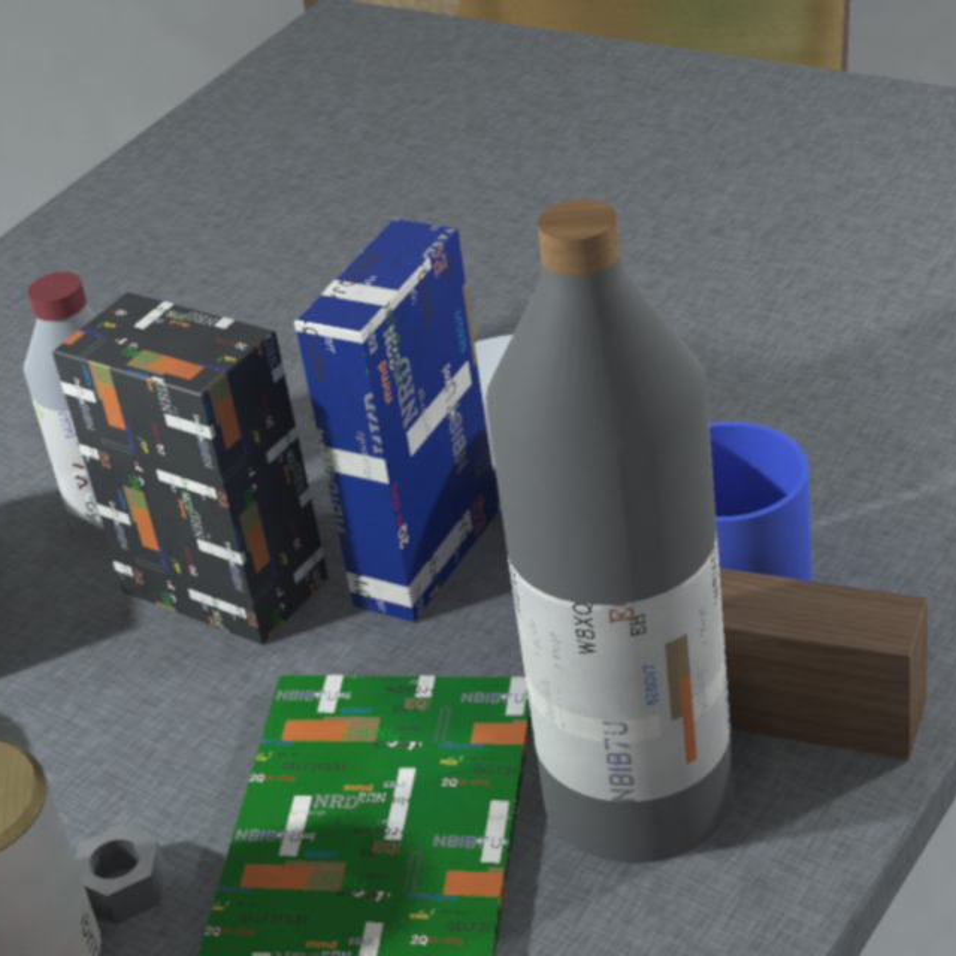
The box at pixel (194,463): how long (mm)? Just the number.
189
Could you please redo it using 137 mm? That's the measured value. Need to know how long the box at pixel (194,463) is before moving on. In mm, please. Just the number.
137
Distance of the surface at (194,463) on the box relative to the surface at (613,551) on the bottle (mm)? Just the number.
202
